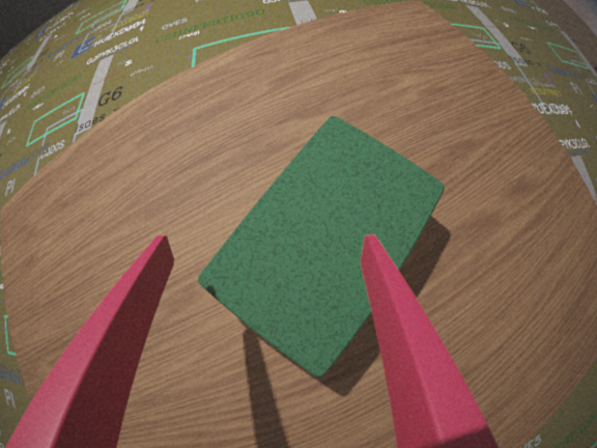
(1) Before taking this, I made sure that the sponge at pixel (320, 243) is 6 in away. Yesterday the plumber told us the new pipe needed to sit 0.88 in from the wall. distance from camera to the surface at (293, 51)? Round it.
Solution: roughly 10 in
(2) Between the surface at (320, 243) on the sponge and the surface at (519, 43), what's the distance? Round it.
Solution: roughly 18 in
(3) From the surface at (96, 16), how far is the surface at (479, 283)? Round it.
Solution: roughly 30 in
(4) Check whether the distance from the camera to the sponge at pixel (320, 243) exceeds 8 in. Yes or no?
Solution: no
